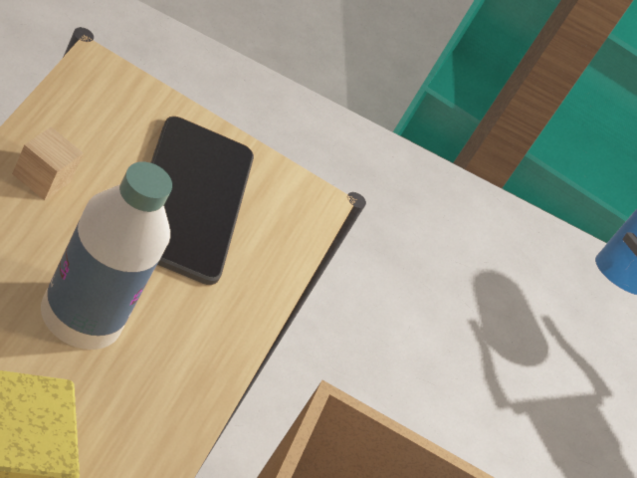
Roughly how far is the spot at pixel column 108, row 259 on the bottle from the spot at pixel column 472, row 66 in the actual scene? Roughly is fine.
about 197 centimetres

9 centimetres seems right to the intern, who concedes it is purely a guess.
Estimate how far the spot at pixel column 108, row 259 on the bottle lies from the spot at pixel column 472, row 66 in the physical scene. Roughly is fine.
about 197 centimetres

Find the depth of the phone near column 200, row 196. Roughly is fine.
about 129 centimetres

